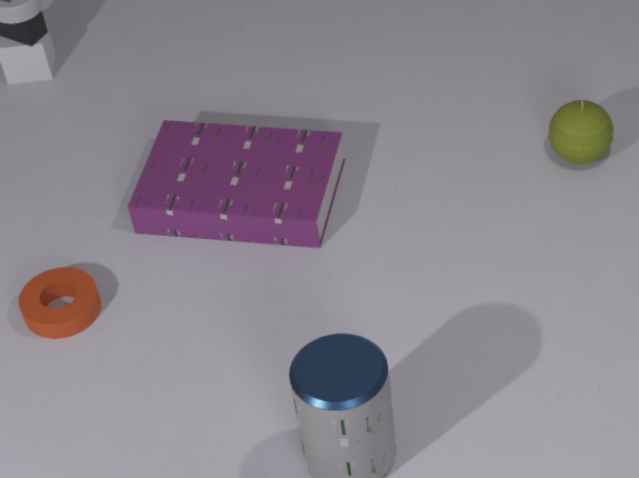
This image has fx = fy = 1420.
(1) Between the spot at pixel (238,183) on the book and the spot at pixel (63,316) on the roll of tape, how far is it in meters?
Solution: 0.2
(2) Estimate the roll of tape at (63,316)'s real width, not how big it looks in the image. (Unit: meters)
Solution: 0.07
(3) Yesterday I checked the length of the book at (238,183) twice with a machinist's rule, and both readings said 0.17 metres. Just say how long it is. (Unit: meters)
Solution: 0.17
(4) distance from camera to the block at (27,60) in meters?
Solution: 1.37
